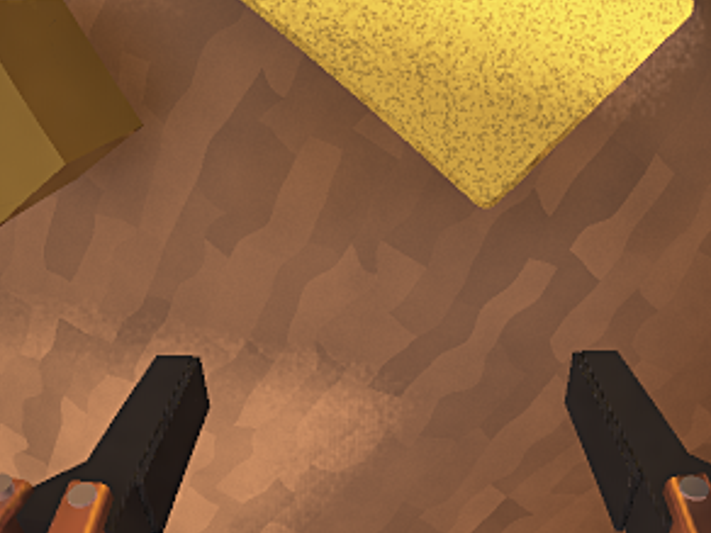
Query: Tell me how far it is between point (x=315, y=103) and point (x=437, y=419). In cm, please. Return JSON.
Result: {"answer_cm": 10.9}
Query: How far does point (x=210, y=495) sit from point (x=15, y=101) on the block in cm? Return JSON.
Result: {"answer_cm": 16.2}
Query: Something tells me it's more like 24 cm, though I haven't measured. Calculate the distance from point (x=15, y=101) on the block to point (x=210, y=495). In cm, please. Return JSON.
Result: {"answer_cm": 16.2}
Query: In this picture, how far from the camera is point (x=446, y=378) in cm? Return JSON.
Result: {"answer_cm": 19}
